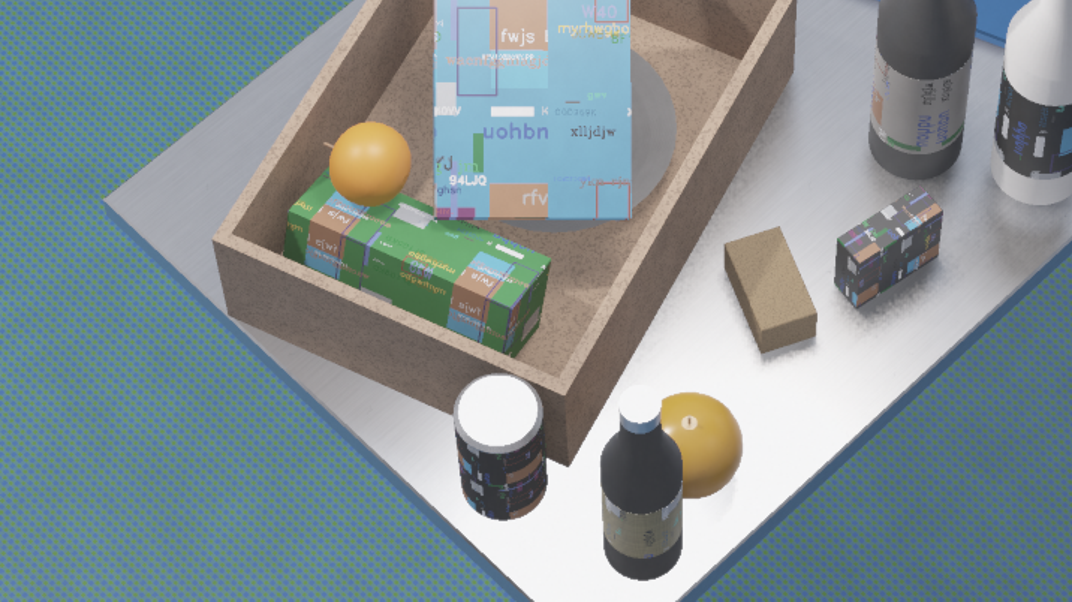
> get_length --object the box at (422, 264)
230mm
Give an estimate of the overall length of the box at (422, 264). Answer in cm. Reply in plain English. Based on your figure, 23 cm.
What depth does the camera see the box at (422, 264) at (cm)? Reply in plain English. 316 cm.
